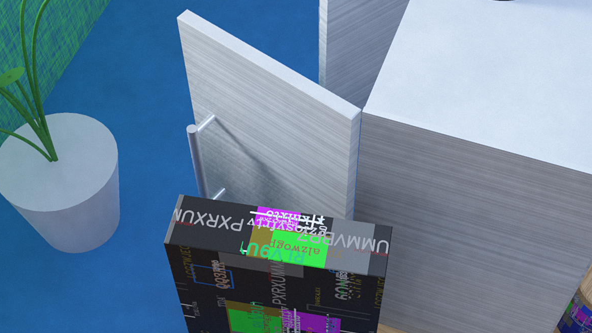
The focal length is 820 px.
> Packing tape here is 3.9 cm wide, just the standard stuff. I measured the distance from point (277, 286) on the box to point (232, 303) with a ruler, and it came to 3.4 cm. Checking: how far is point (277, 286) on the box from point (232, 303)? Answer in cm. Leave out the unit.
3.4
